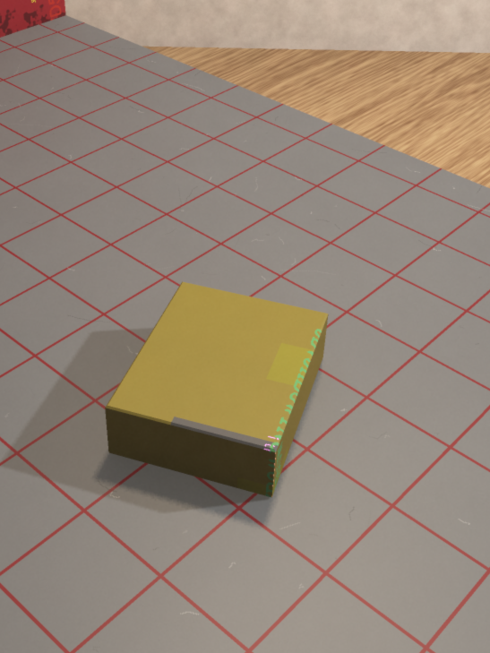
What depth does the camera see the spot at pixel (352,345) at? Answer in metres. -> ~0.44m.
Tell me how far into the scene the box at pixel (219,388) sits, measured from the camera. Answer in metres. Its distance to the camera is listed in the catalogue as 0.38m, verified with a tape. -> 0.38m.
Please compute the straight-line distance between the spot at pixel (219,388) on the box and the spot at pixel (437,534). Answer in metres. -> ~0.1m.
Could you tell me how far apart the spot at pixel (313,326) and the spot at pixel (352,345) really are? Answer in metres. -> ~0.04m.
